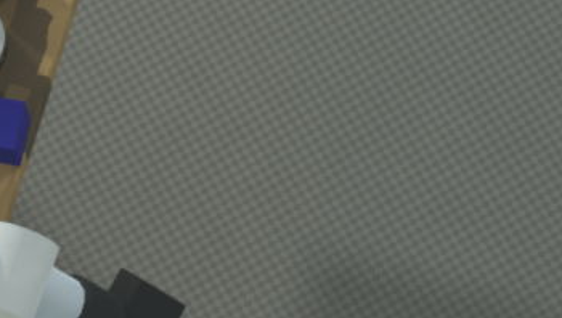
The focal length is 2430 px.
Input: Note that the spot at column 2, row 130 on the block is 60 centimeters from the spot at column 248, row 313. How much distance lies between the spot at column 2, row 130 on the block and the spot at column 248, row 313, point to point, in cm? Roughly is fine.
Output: 60 centimeters.
